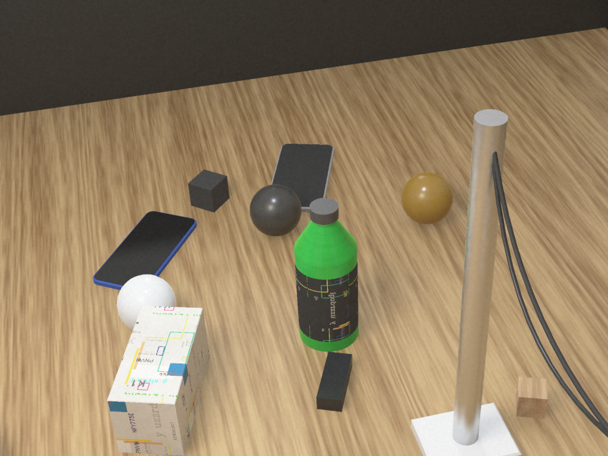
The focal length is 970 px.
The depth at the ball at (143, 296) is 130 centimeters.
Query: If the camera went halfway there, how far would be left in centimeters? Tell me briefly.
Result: Going by the figure you gave, it's 65 centimetres.
